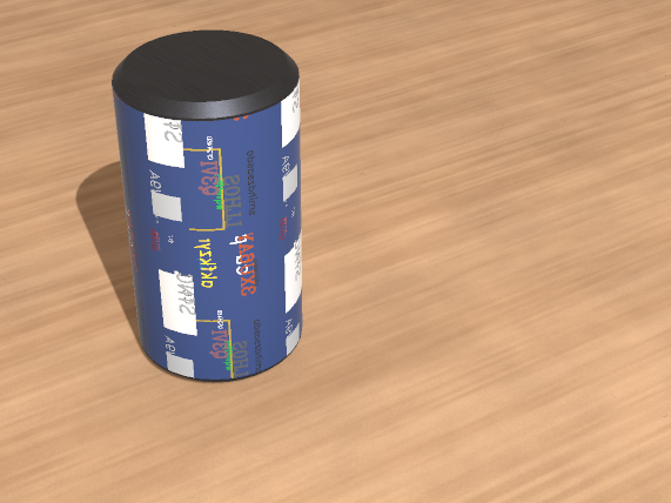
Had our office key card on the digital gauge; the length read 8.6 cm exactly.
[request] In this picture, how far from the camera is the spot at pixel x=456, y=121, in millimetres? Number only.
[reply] 646
